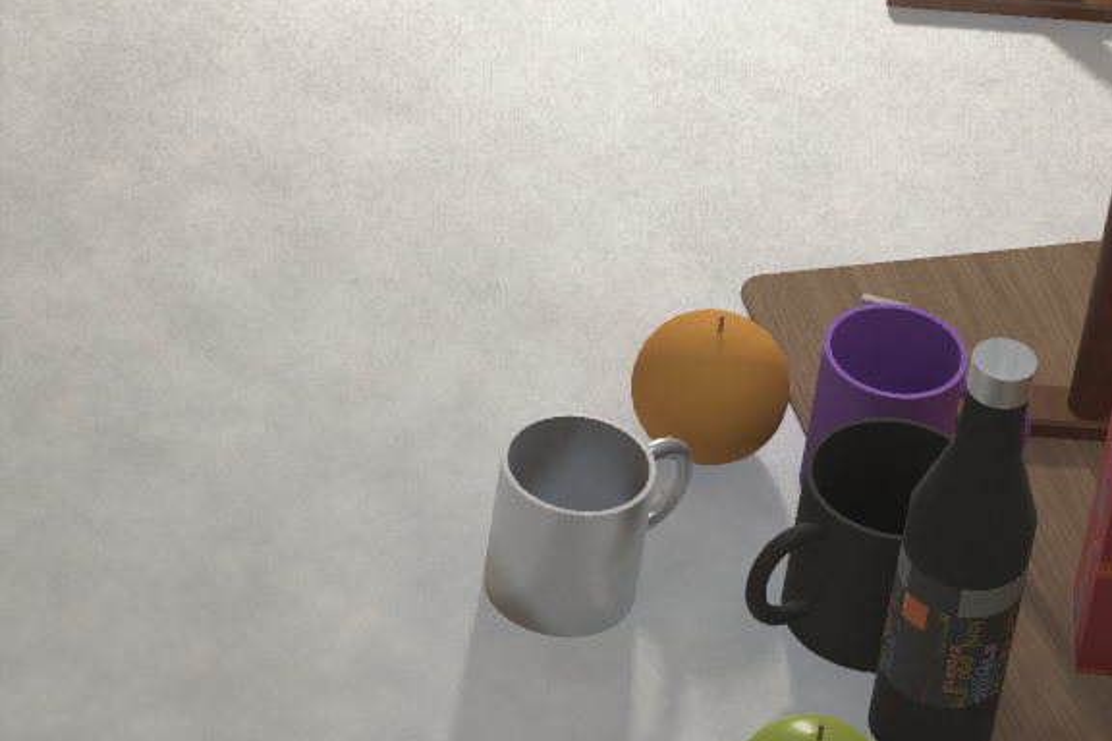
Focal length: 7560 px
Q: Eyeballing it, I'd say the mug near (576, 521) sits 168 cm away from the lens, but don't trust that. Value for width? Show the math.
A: Distance ≈ 358.4 cm
Edges: (494, 502), (644, 546)
Size in the image = √((644 − 494)² + (546 − 502)²) = 156 px
True size = distance × size in the image ÷ focal length = 358.4 × 156 ÷ 7560 = 7.4 cm
